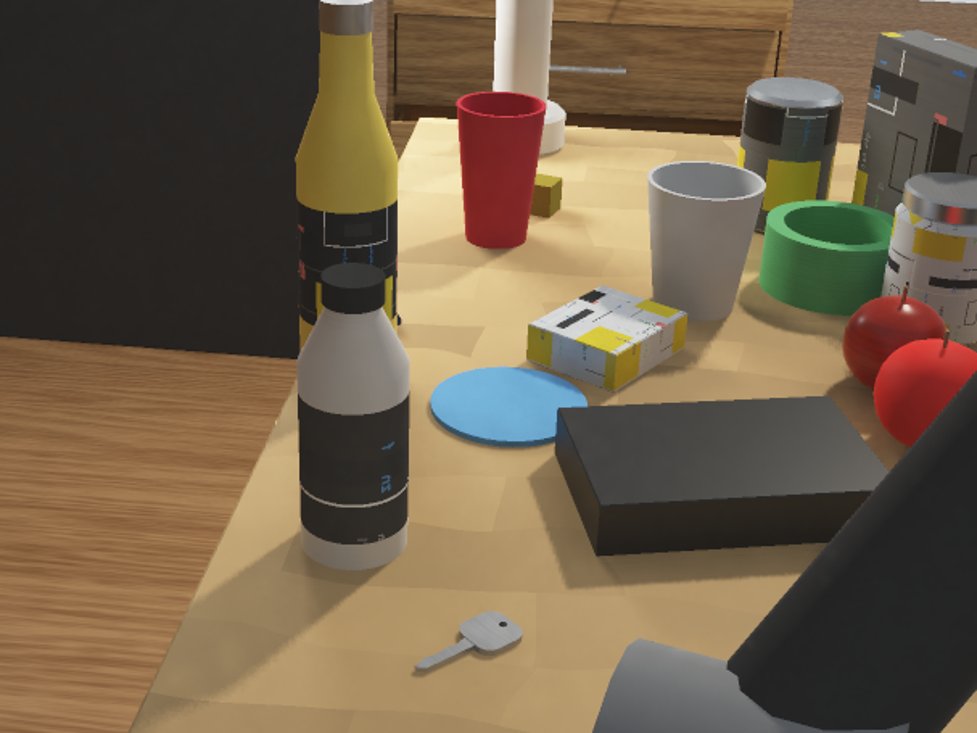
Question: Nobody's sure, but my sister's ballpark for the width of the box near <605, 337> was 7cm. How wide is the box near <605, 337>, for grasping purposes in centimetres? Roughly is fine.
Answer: Approximately 8cm

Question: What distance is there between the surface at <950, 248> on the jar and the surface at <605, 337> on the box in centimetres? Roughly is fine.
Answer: Approximately 23cm

